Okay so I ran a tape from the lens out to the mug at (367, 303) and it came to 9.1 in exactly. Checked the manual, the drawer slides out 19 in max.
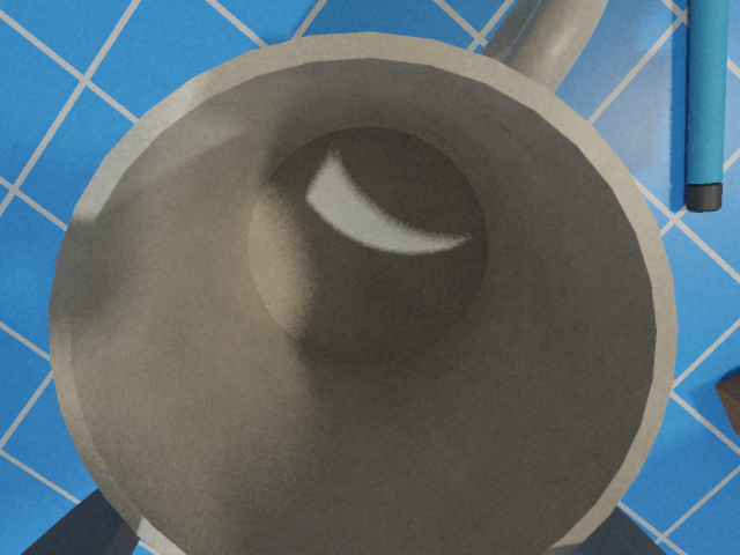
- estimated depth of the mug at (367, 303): 9.1 in.
